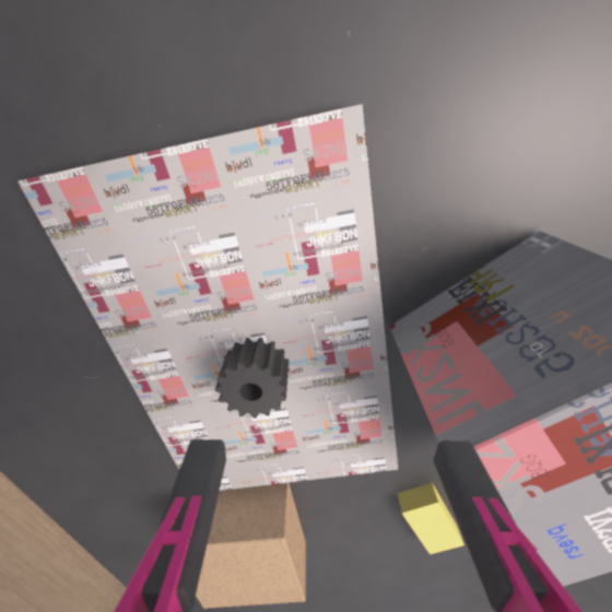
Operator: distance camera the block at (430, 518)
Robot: 243 mm.
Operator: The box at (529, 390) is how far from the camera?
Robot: 106 mm.
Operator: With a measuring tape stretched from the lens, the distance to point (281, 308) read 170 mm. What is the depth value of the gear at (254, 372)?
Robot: 160 mm.
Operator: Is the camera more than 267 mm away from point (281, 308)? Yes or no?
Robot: No.
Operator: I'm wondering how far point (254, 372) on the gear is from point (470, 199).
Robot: 131 mm.
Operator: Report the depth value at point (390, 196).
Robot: 153 mm.
